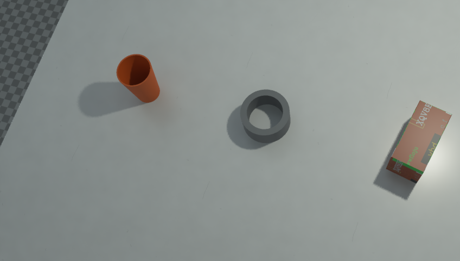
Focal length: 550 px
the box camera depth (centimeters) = 104
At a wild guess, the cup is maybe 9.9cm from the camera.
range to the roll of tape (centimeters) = 117.6
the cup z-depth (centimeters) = 121.9
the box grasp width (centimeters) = 6.4
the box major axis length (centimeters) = 14.9
